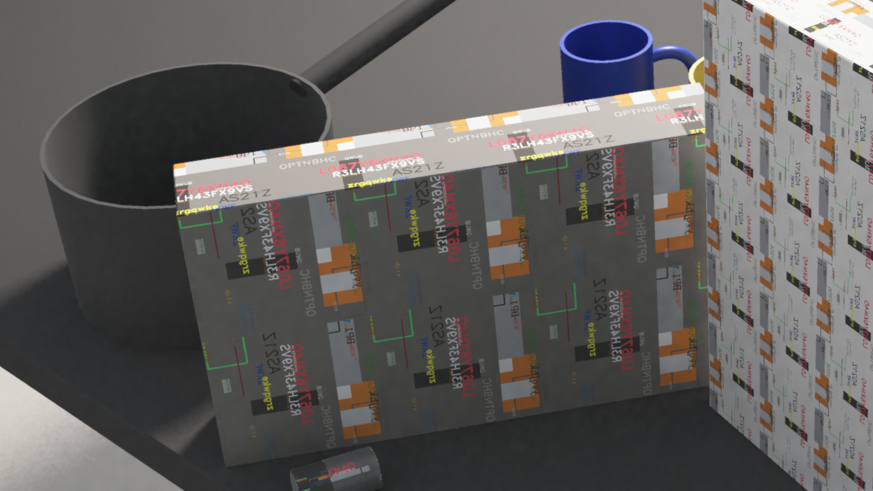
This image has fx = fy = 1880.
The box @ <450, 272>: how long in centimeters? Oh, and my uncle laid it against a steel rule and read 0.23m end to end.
23 cm
